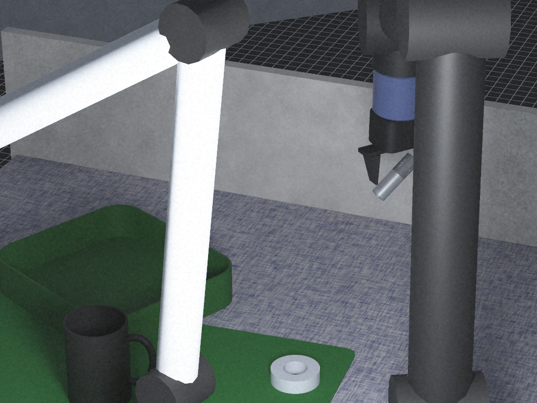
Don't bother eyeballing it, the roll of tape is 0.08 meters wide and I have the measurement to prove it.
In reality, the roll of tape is 0.08 meters wide.
